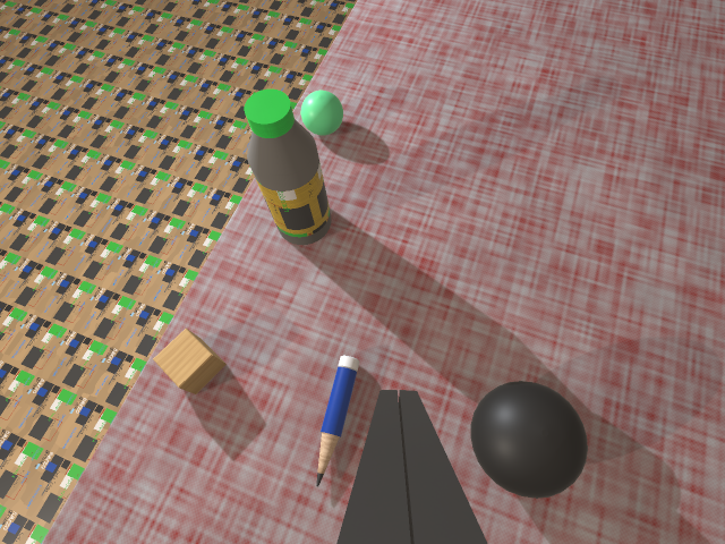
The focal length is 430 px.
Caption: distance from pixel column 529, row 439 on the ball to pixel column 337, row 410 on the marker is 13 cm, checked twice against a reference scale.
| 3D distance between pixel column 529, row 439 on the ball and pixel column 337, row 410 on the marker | 13 cm |
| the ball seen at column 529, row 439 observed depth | 25 cm |
